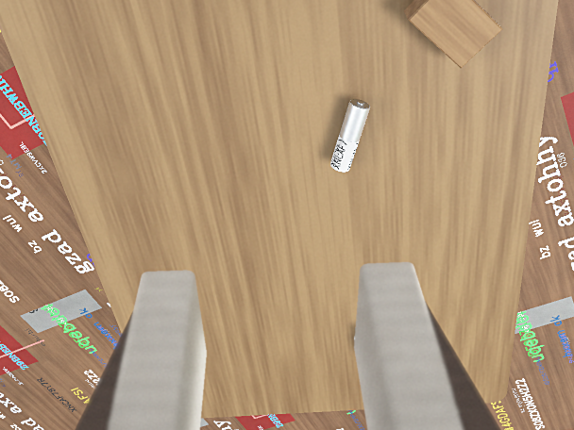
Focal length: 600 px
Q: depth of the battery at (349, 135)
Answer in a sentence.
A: Seen from the camera, the battery at (349, 135) lies at a depth of 40.6 centimetres.
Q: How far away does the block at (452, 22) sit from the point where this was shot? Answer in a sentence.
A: The scene depth at the block at (452, 22) is 35.7 centimetres.
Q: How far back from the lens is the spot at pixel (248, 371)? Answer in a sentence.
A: The camera is separated from the spot at pixel (248, 371) by 56.7 centimetres.
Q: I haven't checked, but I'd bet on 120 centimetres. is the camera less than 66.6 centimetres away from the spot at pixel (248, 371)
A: yes
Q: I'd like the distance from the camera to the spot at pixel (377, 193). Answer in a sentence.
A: Seen from the camera, the spot at pixel (377, 193) lies at a depth of 45 centimetres.
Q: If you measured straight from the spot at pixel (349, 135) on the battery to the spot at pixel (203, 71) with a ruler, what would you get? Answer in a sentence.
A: Measured in 3D, the distance from the spot at pixel (349, 135) on the battery to the spot at pixel (203, 71) is 10.7 centimetres.
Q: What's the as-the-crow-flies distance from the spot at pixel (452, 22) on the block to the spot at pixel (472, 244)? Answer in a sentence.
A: The distance from the spot at pixel (452, 22) on the block to the spot at pixel (472, 244) is 18.8 centimetres.
